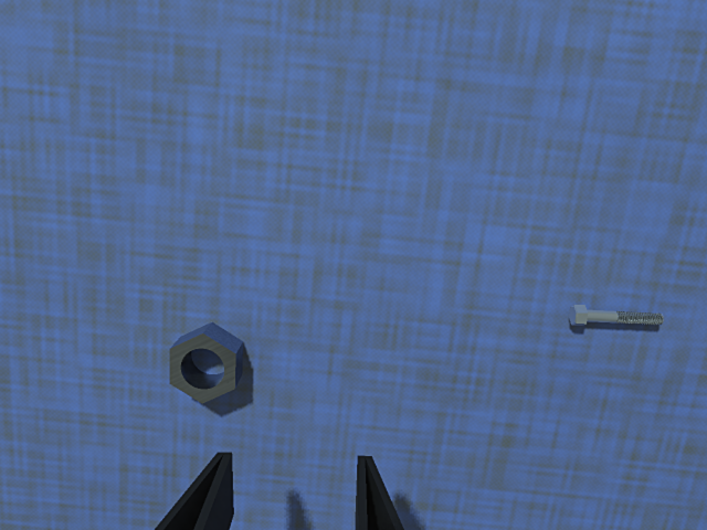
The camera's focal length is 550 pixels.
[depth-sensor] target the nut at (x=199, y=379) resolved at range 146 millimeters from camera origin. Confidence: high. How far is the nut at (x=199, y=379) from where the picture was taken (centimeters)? 14.6 cm
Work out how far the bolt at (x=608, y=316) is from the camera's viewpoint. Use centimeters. 14 cm
